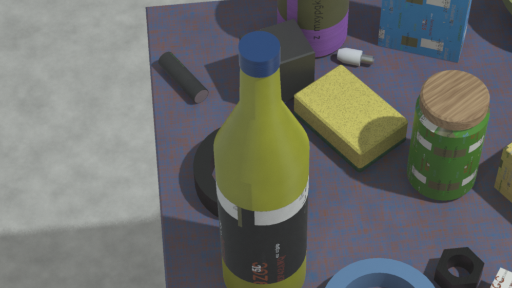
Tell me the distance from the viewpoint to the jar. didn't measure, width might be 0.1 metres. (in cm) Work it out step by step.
True size ≈ 6.5 cm
Edge pixels: (412, 128), (483, 142)
Size in pixels = √((483 - 412)² + (142 - 128)²) = 72 px
Focal length ≈ 1190 px
Distance = focal length · true size / size in pixels = 1190 · 6.5 / 72 = 107.4 cm
